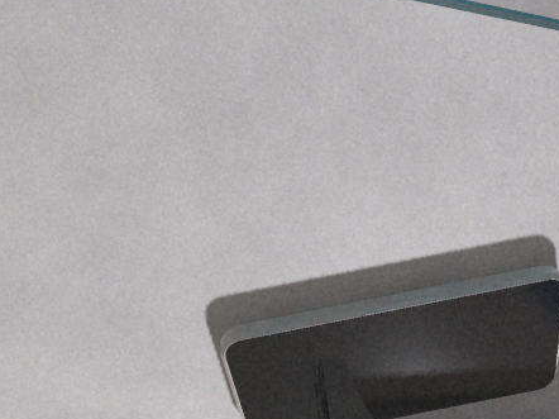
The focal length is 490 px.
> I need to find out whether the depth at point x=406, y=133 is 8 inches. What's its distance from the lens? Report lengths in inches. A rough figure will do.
The distance between the lens and point x=406, y=133 is 7 inches.
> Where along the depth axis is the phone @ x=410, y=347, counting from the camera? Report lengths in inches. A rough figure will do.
The phone @ x=410, y=347 has a depth from the camera of 8 inches.
